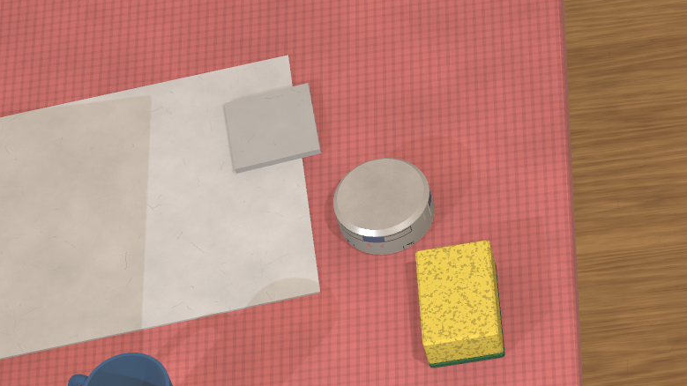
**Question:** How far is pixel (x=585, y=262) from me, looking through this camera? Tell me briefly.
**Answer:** Pixel (x=585, y=262) sits 3.72 m from the camera.

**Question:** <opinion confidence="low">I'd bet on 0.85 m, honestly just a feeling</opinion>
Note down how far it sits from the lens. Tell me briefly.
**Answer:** Seen from the camera, pixel (x=585, y=262) lies at a depth of 3.72 m.

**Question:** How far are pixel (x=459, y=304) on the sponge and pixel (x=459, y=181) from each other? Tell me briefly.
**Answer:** A string stretched from pixel (x=459, y=304) on the sponge to pixel (x=459, y=181) would measure 0.16 m.

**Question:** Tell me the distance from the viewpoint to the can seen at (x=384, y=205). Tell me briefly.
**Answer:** Along the camera's viewing axis, the can seen at (x=384, y=205) is 3.01 m out.

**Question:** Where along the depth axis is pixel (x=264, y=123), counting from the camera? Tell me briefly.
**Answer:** Seen from the camera, pixel (x=264, y=123) lies at a depth of 3.13 m.

